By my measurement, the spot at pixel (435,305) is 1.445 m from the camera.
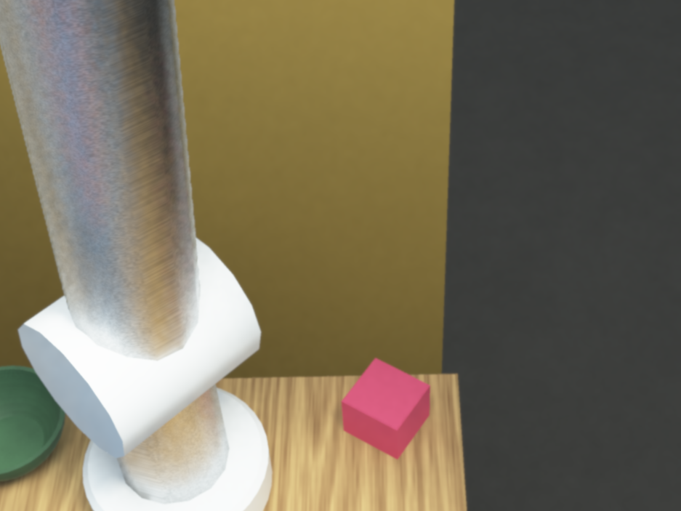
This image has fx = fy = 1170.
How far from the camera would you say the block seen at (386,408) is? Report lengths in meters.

about 0.891 meters

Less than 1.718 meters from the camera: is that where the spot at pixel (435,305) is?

yes

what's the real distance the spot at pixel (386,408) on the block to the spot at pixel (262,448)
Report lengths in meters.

about 0.098 meters

